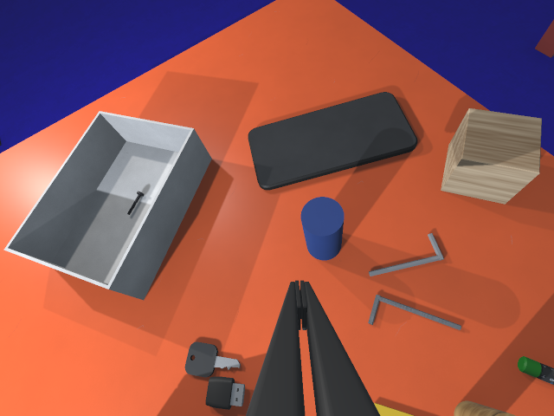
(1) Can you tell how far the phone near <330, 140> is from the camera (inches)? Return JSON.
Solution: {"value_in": 12.3}
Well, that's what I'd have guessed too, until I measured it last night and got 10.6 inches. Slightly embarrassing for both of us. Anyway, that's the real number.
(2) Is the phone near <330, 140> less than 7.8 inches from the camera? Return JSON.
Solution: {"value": false}
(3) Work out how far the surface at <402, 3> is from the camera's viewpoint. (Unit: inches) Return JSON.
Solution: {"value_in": 46}
